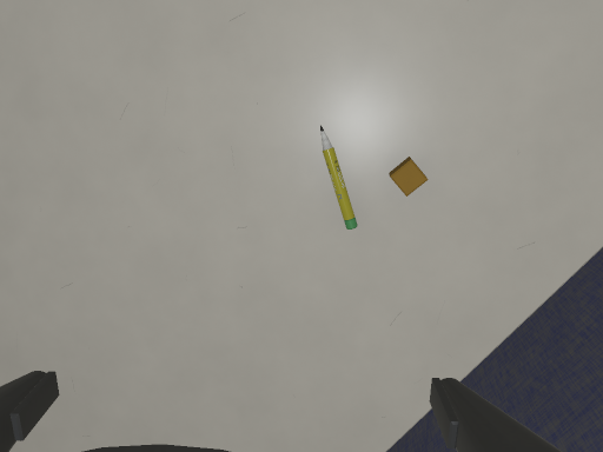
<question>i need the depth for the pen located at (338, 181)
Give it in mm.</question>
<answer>390 millimetres</answer>
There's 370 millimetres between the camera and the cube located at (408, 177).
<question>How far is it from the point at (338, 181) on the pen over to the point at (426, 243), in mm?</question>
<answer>92 millimetres</answer>
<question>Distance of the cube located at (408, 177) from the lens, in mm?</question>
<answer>370 millimetres</answer>
